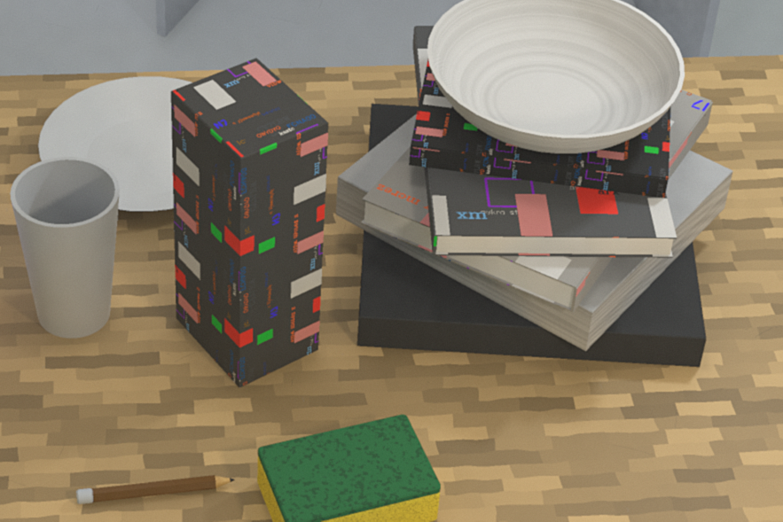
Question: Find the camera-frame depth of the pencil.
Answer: Looks like 119 centimeters.

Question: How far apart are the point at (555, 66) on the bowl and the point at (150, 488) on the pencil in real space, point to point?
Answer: It's about 41.9 centimeters.

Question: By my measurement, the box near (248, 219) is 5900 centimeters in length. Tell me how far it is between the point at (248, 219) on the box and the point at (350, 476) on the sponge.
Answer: About 17.3 centimeters, straight-line.

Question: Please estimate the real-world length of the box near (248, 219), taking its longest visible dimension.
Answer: 5900 centimeters can't be right. It looks like about 22.1 centimeters.

